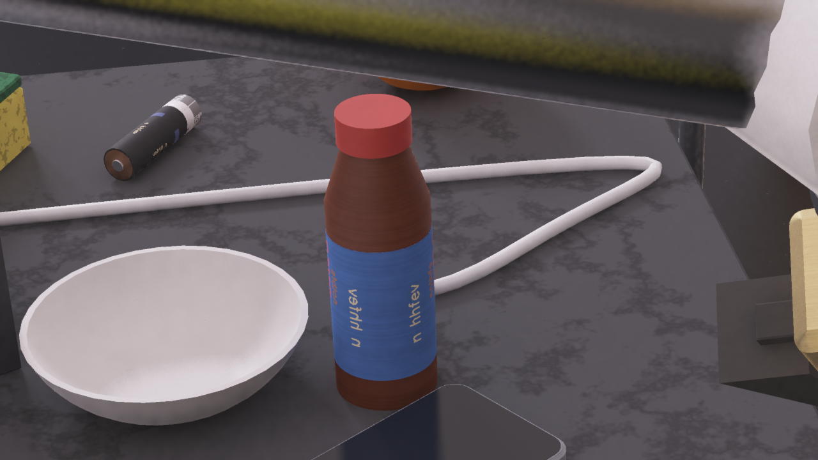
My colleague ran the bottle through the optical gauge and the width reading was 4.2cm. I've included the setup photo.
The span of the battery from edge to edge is 1.8cm.
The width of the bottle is 4.2cm.
